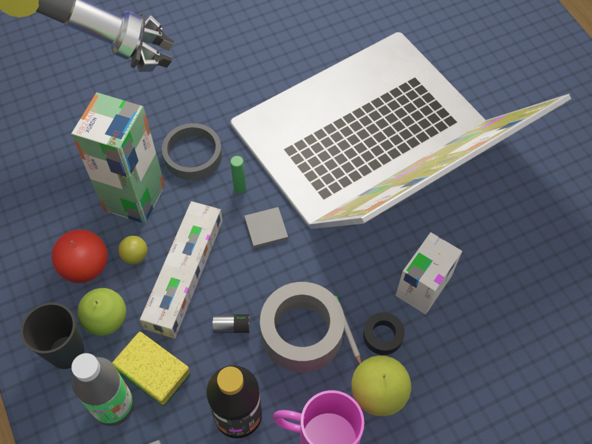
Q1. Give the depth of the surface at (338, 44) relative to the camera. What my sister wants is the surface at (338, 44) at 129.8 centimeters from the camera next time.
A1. around 135.1 centimeters

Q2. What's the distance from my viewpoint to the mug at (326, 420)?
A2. around 103 centimeters

